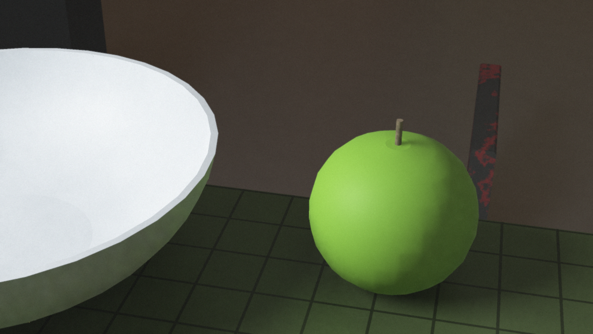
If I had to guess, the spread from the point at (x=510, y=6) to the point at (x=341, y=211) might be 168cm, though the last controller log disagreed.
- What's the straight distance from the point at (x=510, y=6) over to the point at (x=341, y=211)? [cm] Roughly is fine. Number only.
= 268
